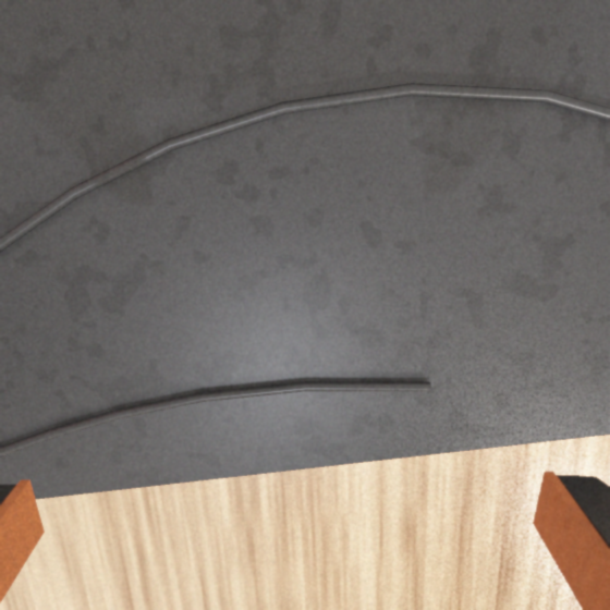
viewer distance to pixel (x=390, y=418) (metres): 0.188
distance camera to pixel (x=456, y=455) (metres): 0.195
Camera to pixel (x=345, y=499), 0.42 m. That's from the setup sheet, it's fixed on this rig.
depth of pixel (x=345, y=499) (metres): 0.42
